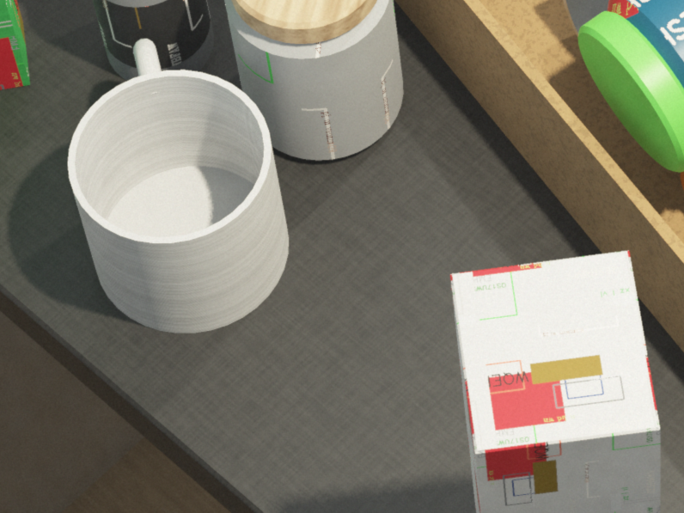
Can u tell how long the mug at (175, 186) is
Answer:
about 0.13m
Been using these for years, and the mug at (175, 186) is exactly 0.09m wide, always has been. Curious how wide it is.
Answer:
0.09m
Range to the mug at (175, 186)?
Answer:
about 1.56m
